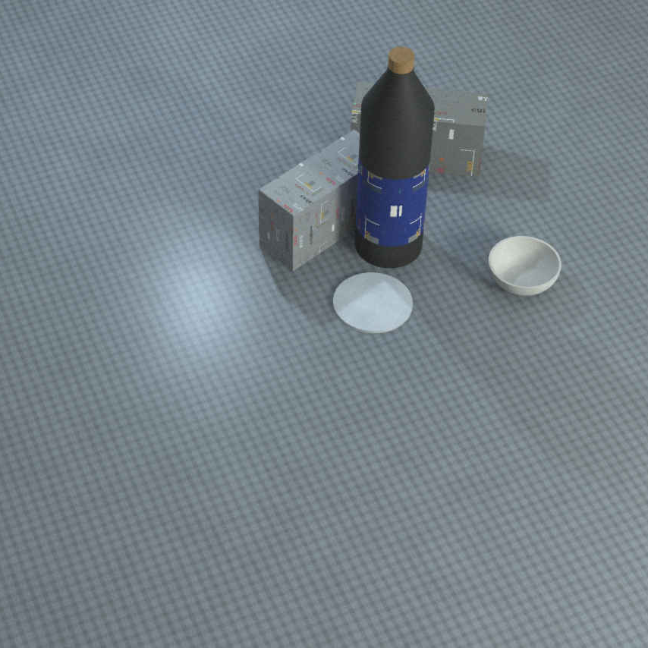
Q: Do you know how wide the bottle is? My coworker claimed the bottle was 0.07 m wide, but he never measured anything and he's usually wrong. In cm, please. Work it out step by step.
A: Depth ≈ 199.2 cm
Endpoints: (359, 154), (430, 160)
Size in pixels = √((430 - 359)² + (160 - 154)²) = 71 px
Focal length ≈ 1650 px
True size = depth × size in pixels / focal length = 199.2 × 71 / 1650 = 8.6 cm
